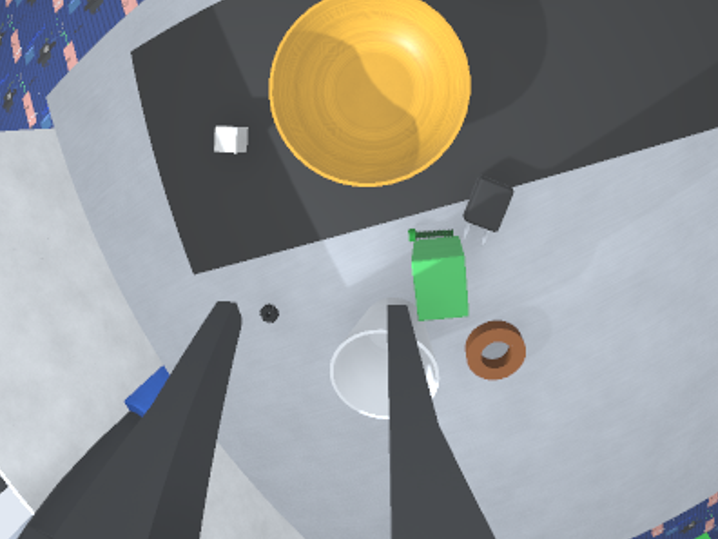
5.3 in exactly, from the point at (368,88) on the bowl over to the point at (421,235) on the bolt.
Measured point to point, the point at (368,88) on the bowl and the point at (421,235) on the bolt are 5.3 in apart.
